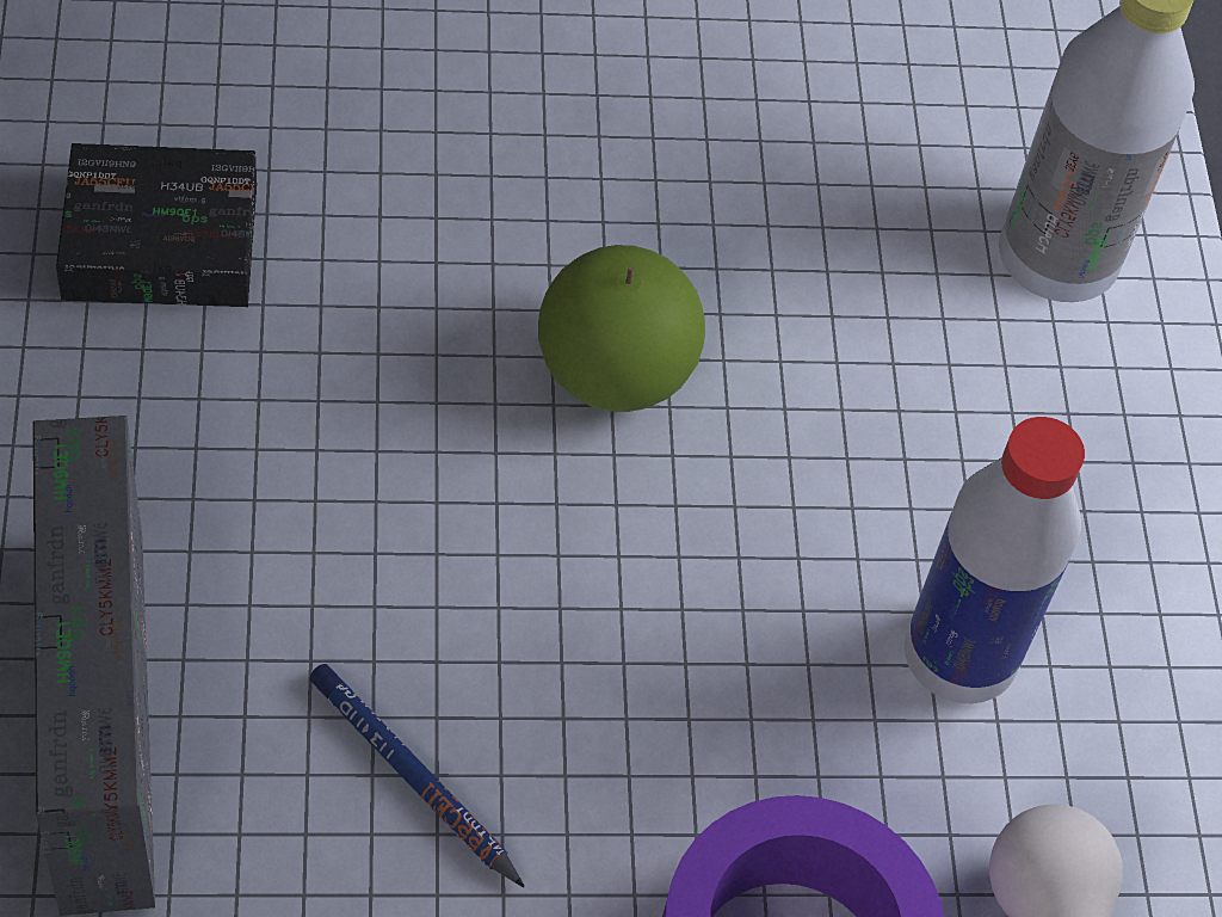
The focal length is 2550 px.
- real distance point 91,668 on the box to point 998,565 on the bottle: 35.8 cm
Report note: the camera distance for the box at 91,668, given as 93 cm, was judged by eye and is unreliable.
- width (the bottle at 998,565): 5 cm
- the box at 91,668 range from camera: 97.7 cm
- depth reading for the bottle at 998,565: 101.7 cm
